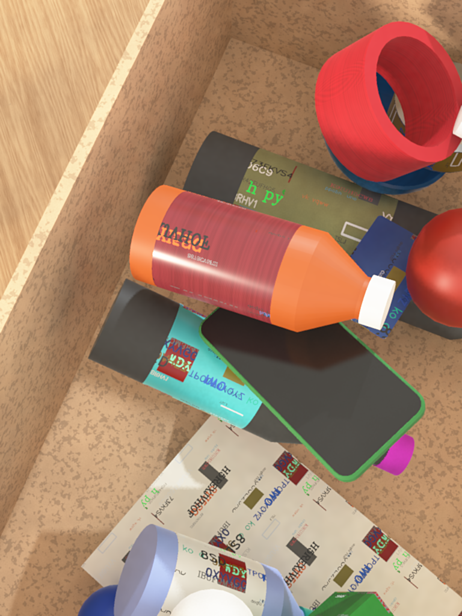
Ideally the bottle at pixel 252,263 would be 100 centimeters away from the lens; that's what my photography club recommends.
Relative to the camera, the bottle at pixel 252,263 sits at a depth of 51.7 centimeters.
